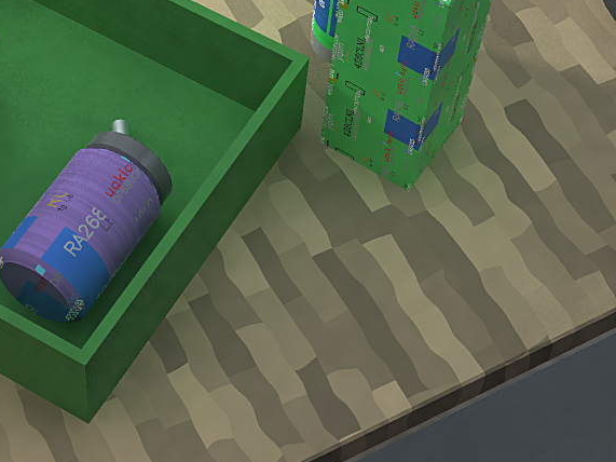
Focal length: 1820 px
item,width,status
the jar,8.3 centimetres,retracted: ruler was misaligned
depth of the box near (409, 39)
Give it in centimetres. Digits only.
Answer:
107.1
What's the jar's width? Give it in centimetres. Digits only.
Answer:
6.3
